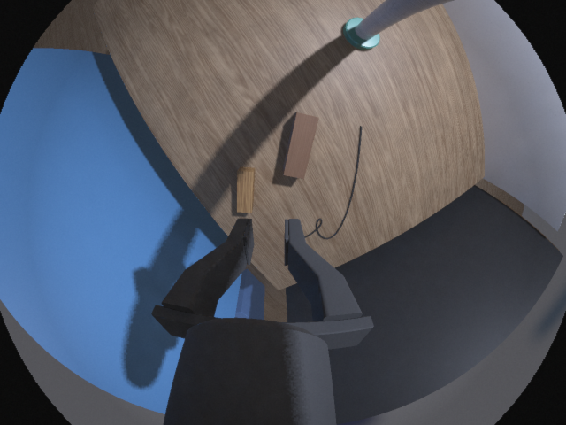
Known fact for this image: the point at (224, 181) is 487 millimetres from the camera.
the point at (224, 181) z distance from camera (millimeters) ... 487
